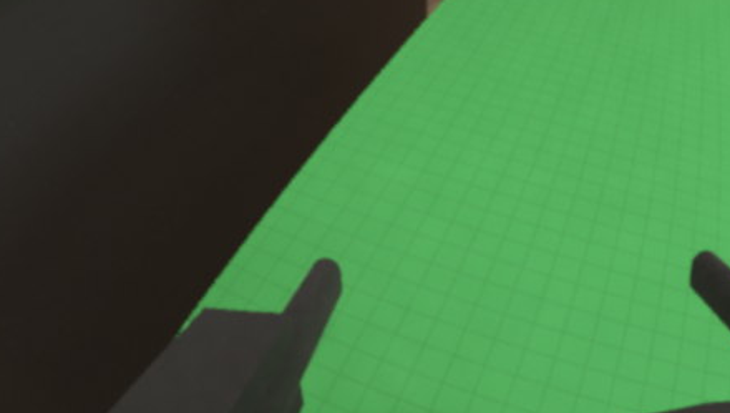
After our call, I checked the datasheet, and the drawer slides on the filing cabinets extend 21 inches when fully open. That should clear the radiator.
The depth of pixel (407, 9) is 49.9 inches.
